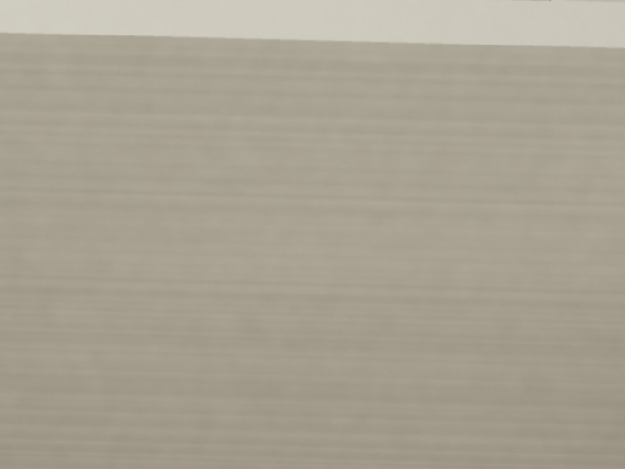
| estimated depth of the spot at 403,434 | 33.3 centimetres |
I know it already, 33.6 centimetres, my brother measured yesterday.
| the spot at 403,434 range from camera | 33.6 centimetres |
